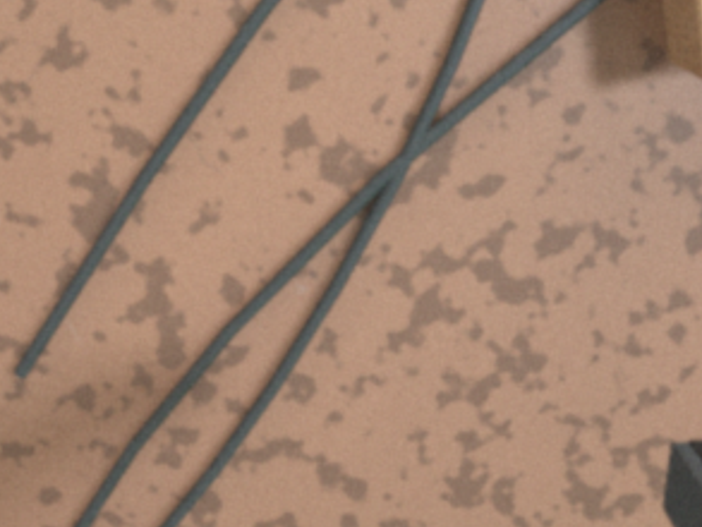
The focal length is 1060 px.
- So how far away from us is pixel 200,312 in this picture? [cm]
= 24.6
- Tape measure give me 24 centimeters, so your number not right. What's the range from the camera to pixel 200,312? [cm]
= 24
